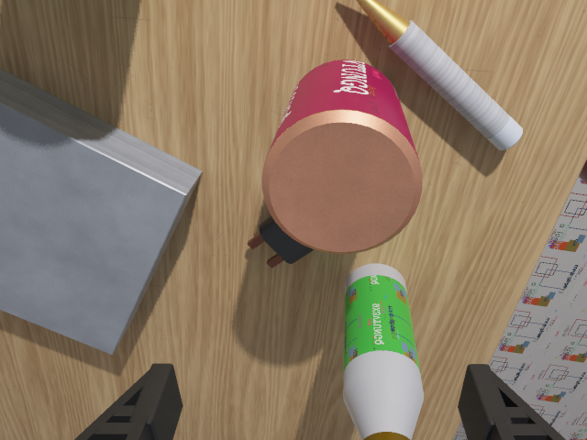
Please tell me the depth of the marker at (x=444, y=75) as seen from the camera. 26.1 cm
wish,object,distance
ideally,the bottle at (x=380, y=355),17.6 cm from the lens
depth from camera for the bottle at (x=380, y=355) 27.7 cm
